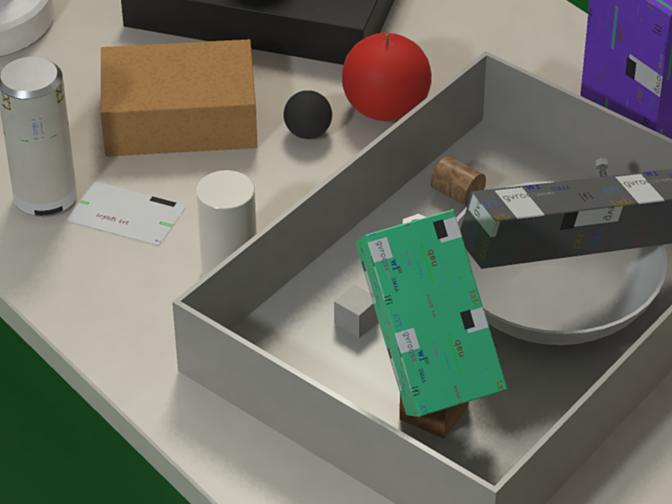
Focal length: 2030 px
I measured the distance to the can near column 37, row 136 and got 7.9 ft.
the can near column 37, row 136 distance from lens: 7.9 ft
